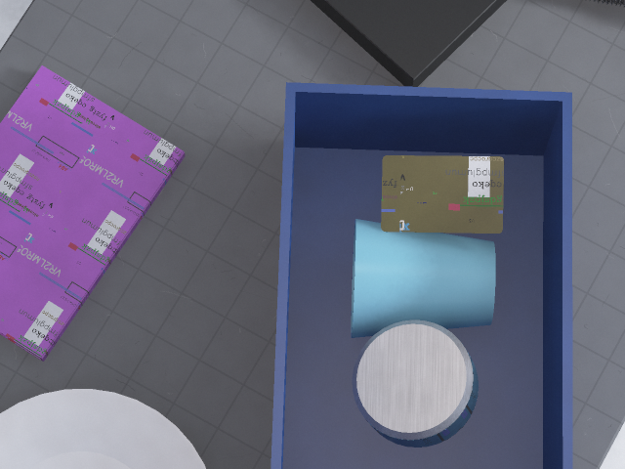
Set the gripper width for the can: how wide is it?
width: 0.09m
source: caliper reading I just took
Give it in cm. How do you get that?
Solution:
Actual size = 9.0 cm, as given
So the width is 9.0 cm.
